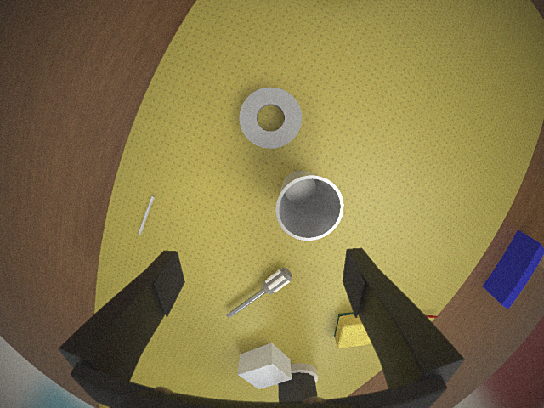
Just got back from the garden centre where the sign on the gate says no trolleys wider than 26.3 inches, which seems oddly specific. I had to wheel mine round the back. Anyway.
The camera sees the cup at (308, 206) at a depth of 11.9 inches.
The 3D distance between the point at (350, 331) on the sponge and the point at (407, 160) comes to 11.1 inches.
